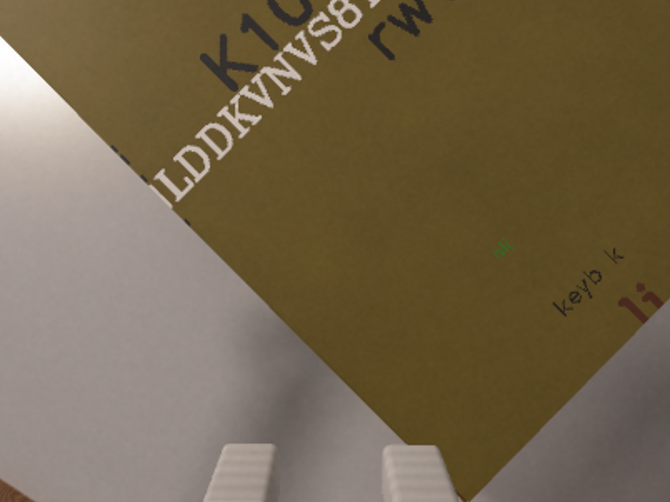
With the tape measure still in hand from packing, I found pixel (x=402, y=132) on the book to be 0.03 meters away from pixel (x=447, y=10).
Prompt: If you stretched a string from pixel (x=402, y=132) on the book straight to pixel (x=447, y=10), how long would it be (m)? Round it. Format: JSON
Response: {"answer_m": 0.03}

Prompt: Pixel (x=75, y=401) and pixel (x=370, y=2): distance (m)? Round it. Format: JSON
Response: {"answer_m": 0.13}

